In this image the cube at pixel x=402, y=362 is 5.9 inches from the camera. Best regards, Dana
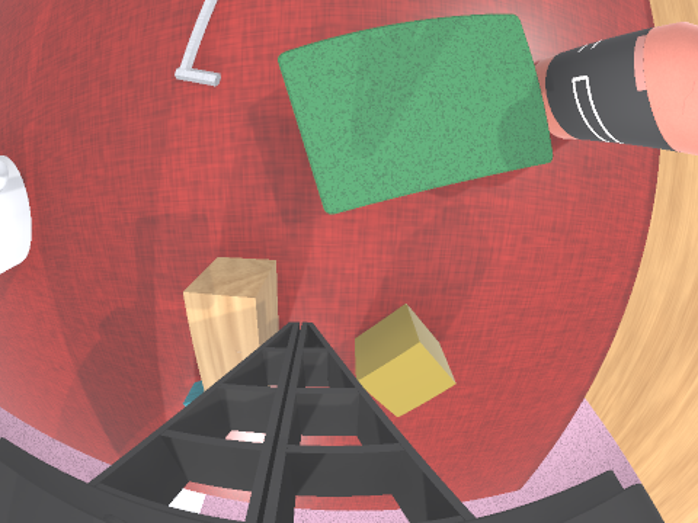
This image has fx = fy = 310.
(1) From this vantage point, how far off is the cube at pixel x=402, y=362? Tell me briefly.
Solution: The depth at the cube at pixel x=402, y=362 is 5.9 inches.
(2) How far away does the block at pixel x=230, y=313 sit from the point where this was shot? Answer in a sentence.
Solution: Relative to the camera, the block at pixel x=230, y=313 sits at a depth of 5.2 inches.
